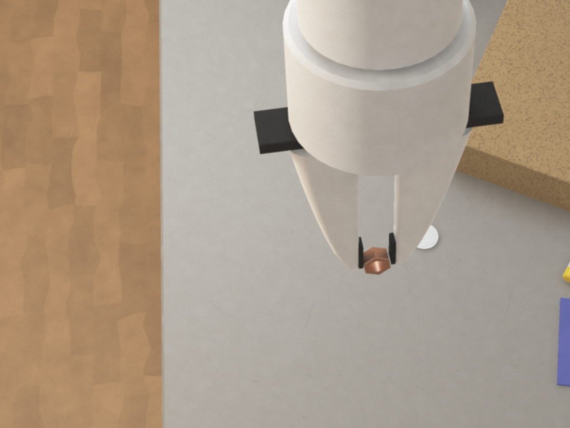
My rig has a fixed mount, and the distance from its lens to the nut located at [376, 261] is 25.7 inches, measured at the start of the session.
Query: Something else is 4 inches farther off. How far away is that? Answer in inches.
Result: It works out to 29.7 inches.
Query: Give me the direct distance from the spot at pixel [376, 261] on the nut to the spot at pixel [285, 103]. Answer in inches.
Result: It comes to 17.7 inches.
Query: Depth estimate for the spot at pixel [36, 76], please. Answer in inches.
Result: 78.2 inches from the camera.
